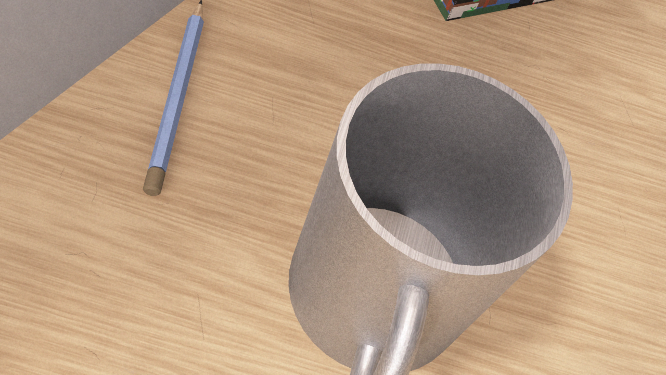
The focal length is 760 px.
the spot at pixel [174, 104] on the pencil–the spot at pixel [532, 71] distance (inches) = 7.7
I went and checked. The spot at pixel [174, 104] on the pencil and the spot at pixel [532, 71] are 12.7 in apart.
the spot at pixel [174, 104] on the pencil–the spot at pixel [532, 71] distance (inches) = 12.7
